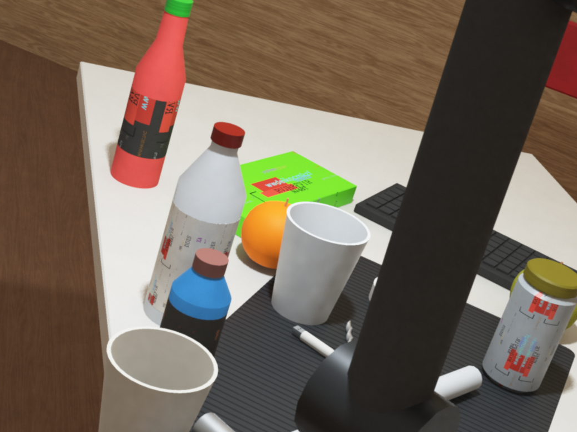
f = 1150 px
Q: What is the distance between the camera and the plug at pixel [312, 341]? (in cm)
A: about 115.3 cm
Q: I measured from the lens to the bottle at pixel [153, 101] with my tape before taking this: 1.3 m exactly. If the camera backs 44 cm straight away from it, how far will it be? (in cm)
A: 174 cm
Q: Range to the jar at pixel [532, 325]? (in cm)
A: about 113.3 cm
